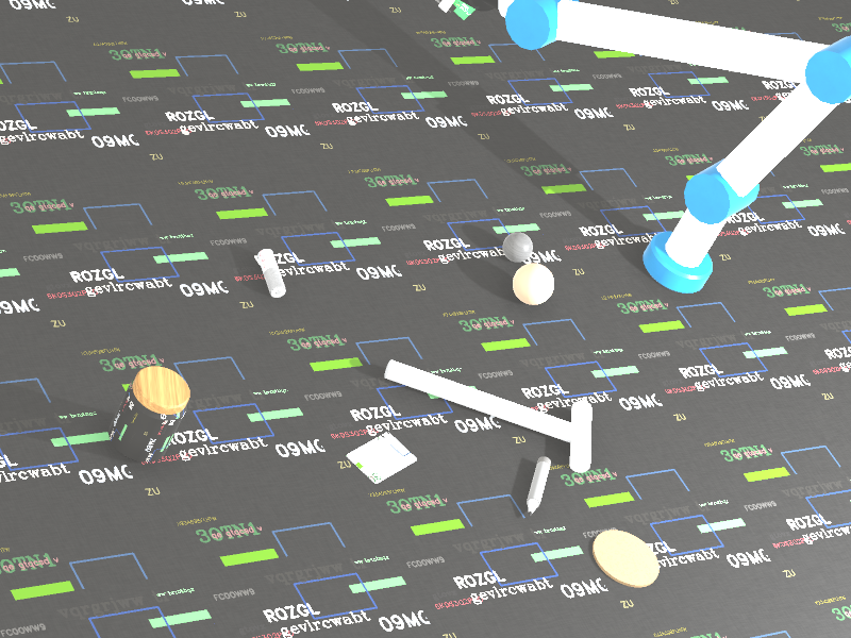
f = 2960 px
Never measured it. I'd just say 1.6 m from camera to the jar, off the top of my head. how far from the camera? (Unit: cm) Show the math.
Real size ≈ 11.6 cm
Edges: (127, 457), (171, 370)
Size in the image = √((171 - 127)² + (457 - 370)²) = 97 px
Depth = focal length × real size / size in the image = 2960 × 11.6 / 97 = 354.0 cm
